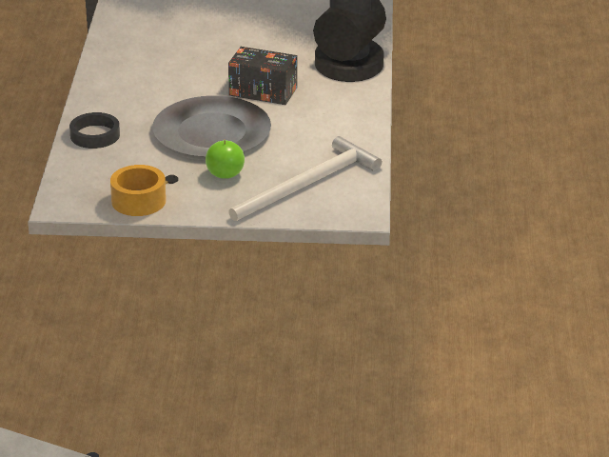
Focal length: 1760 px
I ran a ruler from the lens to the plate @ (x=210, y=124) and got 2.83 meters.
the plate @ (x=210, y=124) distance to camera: 2.83 meters
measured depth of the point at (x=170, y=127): 2.81 meters
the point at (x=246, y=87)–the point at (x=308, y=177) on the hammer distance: 0.28 meters
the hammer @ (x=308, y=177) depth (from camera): 2.67 meters
